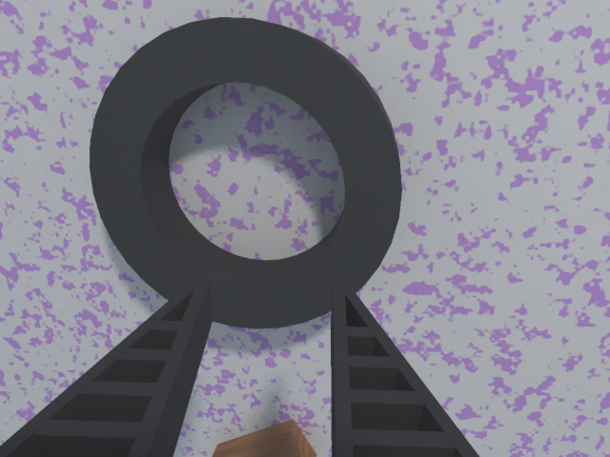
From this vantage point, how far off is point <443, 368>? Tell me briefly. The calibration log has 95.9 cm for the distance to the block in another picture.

20.6 cm, roughly.

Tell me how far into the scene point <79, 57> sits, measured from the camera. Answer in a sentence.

Its depth is about 18.3 cm.

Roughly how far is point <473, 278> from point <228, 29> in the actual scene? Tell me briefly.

roughly 13.4 cm

